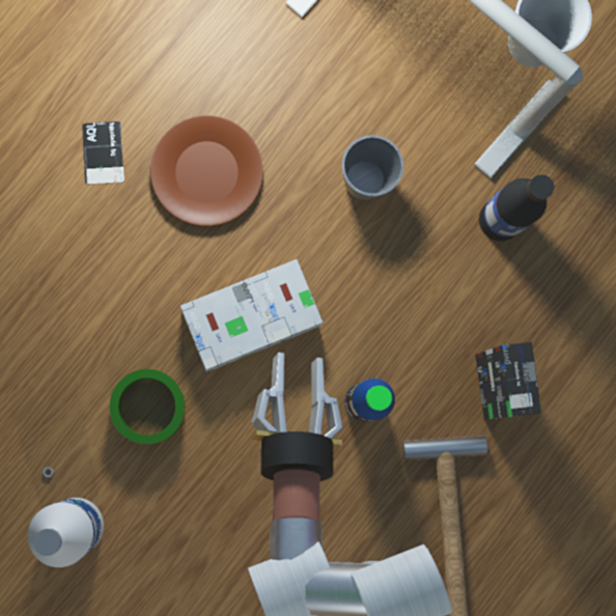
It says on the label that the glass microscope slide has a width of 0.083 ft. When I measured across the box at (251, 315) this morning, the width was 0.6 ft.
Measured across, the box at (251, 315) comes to 0.6 ft.
